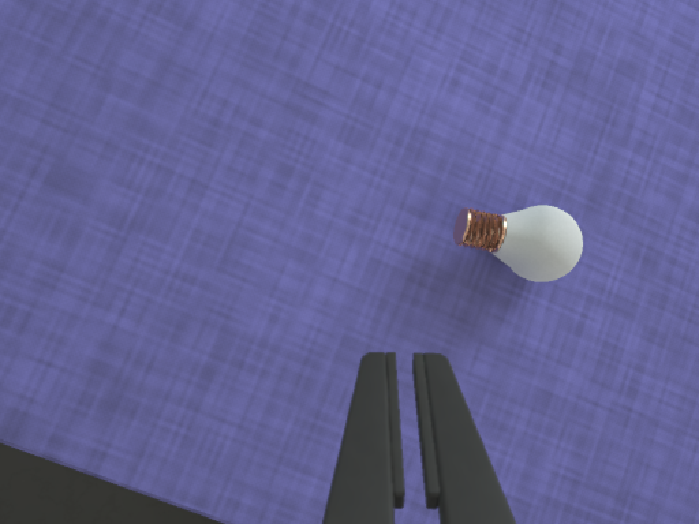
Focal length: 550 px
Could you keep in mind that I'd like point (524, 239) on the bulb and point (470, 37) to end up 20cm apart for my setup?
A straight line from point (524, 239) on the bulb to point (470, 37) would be 10.3cm long.
